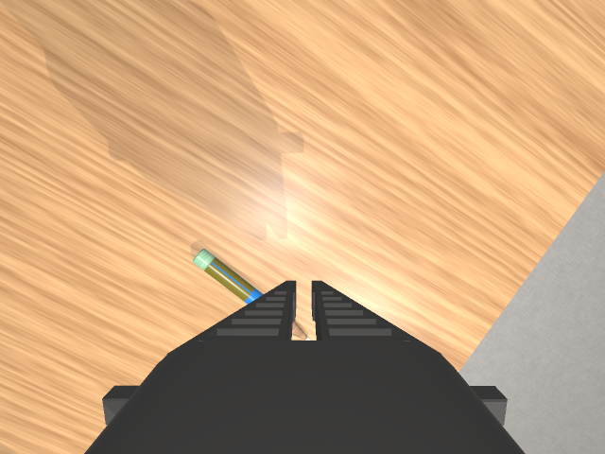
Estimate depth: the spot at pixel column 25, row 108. 18 centimeters
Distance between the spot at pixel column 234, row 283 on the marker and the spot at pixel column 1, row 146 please 18.6 centimeters
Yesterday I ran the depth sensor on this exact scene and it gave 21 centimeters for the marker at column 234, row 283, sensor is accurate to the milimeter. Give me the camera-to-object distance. 21 centimeters
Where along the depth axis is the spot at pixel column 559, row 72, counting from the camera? 21.6 centimeters
